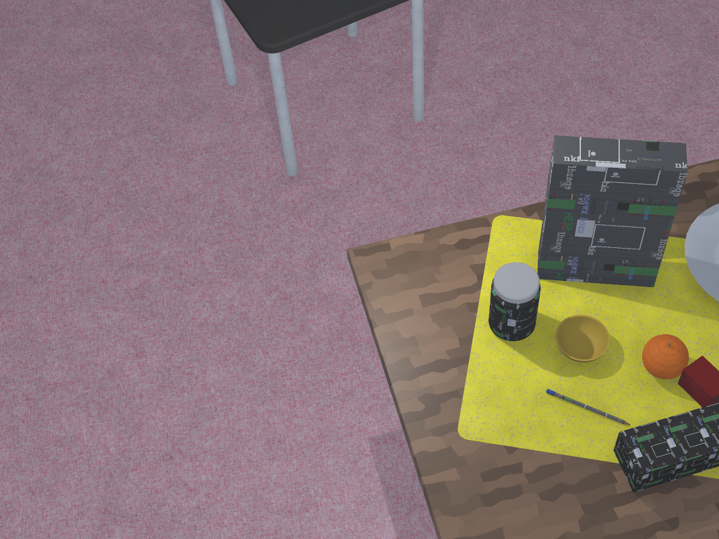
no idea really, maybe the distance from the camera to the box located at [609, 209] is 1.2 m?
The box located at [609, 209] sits 1.7 m from the camera.
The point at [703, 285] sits 1.8 m from the camera.
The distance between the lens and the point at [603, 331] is 1.8 m.
